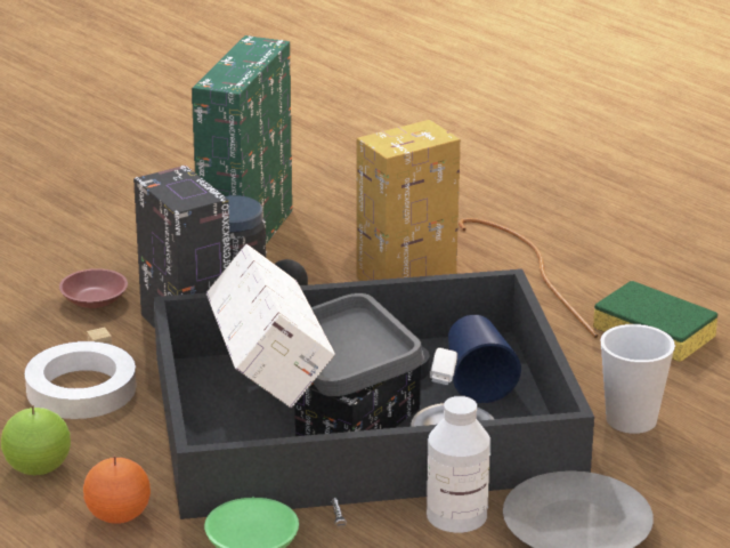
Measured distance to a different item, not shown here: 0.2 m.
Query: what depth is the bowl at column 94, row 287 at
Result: 2.3 m
